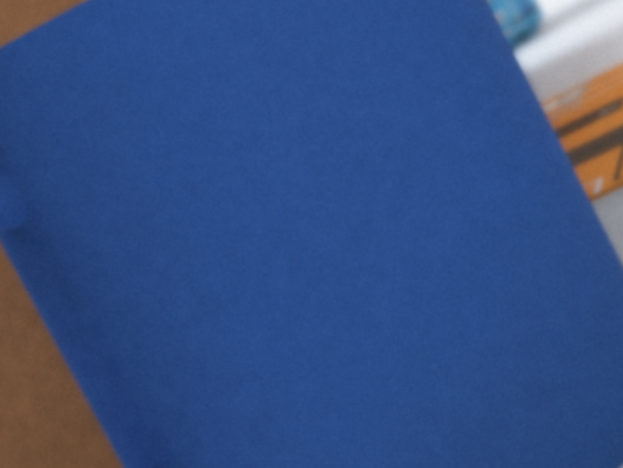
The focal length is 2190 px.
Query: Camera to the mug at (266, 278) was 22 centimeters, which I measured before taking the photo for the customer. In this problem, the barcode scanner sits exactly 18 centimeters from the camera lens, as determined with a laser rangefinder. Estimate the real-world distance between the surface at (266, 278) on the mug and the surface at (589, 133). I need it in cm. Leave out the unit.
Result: 13.7
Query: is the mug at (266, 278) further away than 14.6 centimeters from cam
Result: Yes.
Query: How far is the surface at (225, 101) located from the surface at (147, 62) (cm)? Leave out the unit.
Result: 0.9
